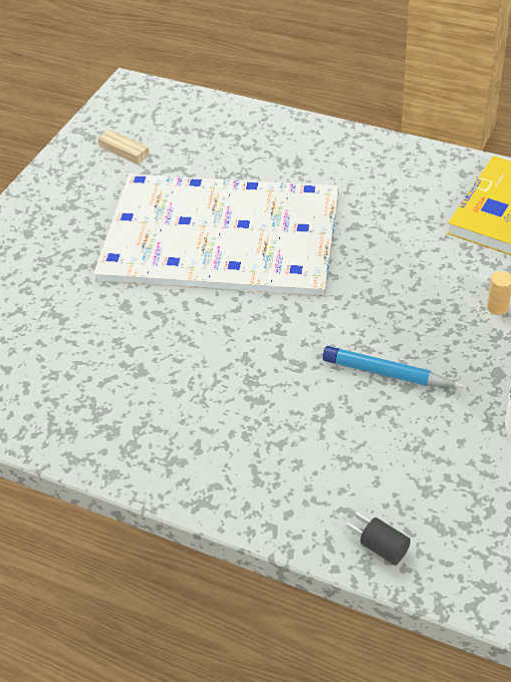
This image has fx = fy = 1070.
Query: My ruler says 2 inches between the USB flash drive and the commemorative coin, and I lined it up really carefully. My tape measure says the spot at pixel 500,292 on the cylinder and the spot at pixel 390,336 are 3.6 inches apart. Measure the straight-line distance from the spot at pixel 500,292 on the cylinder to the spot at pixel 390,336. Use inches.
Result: 3.6 inches
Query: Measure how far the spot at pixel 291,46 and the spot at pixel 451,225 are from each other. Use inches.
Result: about 61.3 inches
